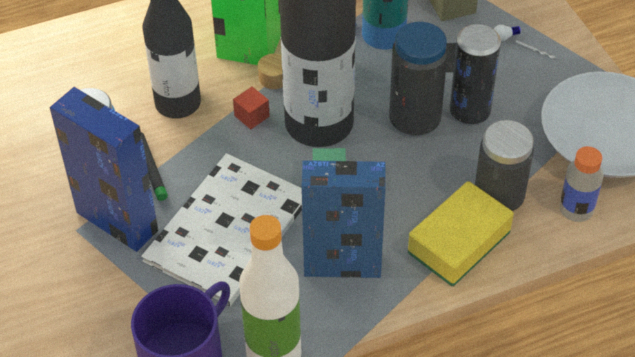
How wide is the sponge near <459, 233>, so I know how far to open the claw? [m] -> 0.08
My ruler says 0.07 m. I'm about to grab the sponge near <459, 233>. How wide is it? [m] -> 0.07
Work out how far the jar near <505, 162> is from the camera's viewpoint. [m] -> 1.27
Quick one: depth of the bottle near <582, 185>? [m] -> 1.29
